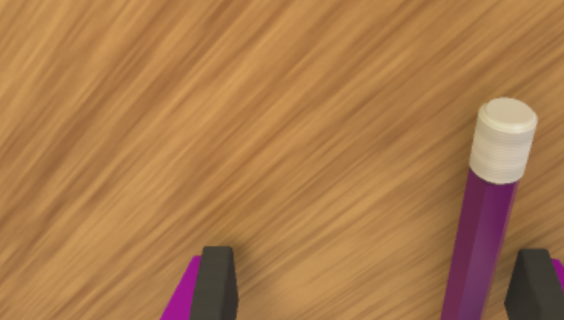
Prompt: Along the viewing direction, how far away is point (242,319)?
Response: 14.4 centimeters

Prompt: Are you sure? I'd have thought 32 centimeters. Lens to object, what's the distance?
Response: 14.4 centimeters

